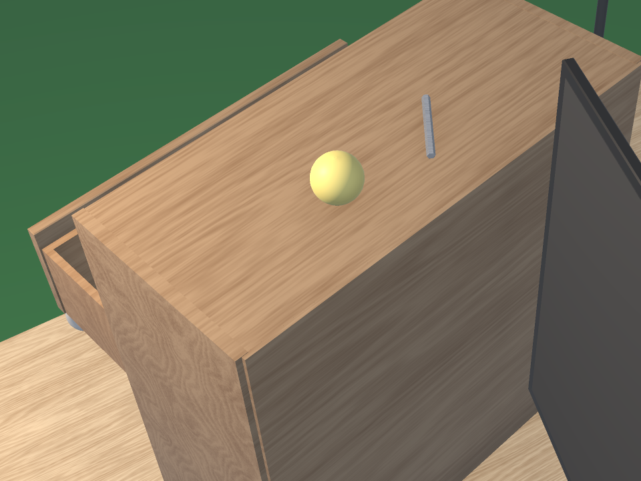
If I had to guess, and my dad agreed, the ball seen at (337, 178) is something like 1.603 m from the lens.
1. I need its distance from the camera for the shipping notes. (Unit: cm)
The depth is 75.1 cm.
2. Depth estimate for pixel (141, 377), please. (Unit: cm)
Depth: 89.9 cm.
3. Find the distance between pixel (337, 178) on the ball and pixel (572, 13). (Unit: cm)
Somewhere around 257.5 cm.
